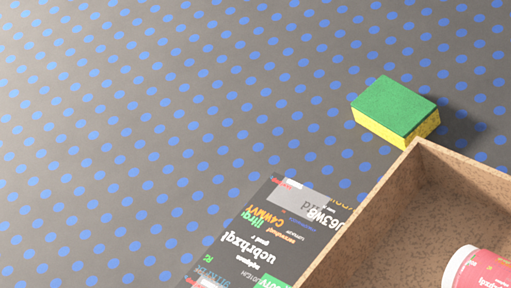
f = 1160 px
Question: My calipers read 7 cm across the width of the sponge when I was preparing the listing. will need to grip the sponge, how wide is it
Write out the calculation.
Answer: True span ~ 7.0 cm (as stated)
There's nothing to calculate: the width is 7.0 cm.
